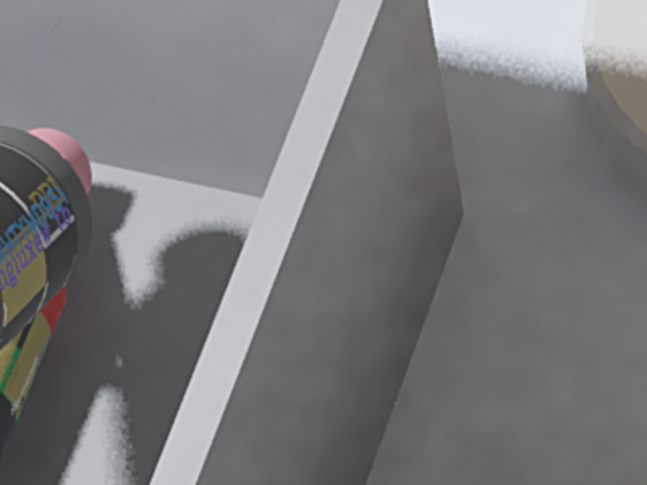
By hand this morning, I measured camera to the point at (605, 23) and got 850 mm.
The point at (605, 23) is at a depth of 850 mm.
